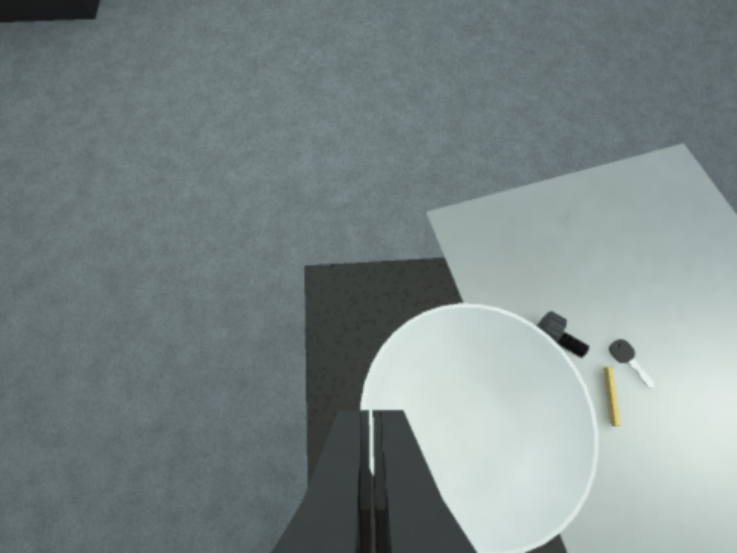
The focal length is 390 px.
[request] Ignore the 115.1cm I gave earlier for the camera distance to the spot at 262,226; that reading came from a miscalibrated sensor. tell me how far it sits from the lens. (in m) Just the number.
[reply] 1.256
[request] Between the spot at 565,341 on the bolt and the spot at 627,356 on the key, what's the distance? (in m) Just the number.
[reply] 0.076
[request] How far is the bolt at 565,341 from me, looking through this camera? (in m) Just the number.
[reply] 0.384
